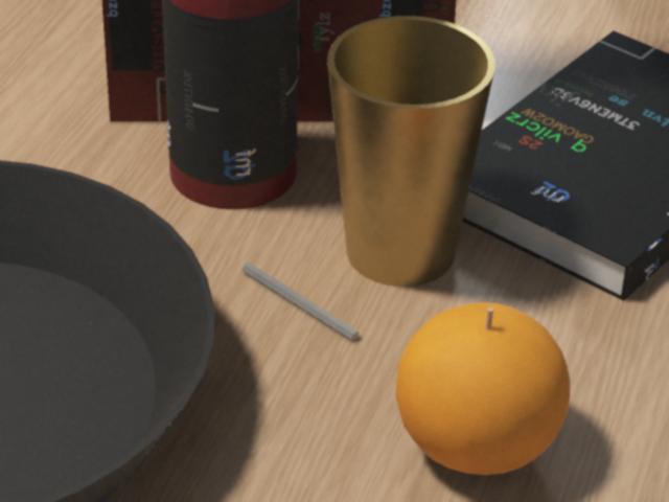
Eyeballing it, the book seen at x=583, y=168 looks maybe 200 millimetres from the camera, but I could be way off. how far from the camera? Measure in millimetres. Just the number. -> 940
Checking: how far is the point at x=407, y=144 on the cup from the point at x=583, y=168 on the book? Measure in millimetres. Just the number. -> 140
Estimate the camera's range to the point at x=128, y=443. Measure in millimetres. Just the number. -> 807
